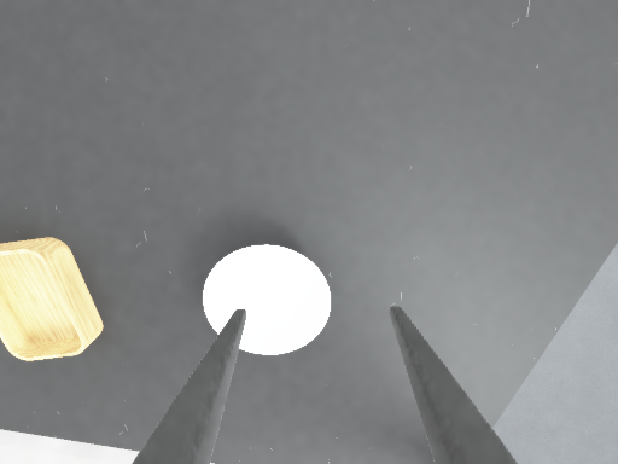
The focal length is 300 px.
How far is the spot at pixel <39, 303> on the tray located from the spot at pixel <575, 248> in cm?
approximately 57.5 centimetres

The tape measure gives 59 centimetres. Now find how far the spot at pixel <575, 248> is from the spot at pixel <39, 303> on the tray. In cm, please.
59 centimetres

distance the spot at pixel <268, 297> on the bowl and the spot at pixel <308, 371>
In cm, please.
approximately 11.9 centimetres

